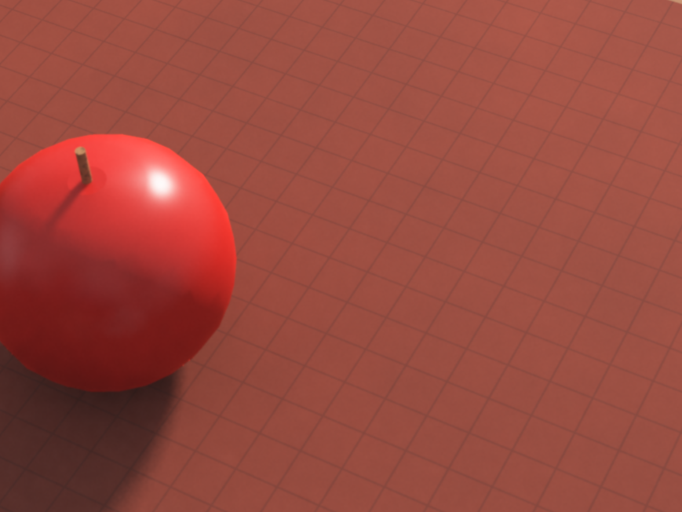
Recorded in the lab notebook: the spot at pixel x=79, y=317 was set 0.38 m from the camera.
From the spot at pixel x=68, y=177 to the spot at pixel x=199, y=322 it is 0.047 m.
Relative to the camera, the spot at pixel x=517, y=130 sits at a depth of 0.475 m.
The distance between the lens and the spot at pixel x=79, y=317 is 0.38 m.
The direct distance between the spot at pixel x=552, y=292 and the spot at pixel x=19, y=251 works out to 0.143 m.
